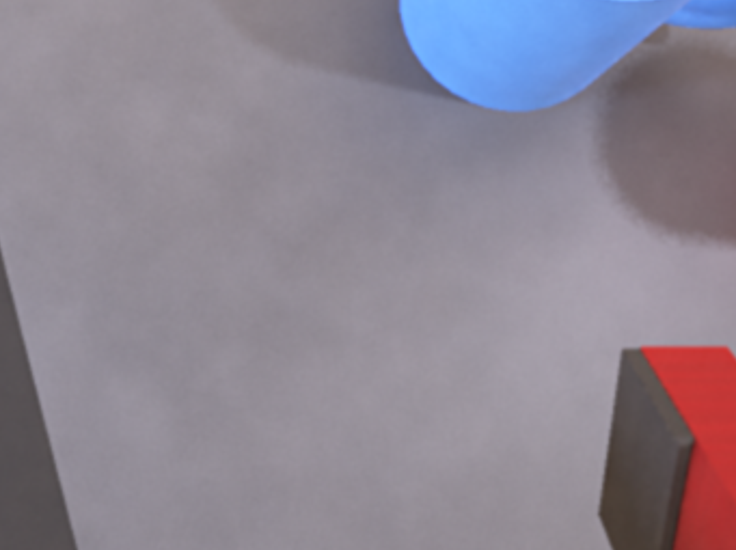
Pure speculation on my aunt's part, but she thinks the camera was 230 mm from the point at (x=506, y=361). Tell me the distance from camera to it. 273 mm
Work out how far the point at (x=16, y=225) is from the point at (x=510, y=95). 164 mm
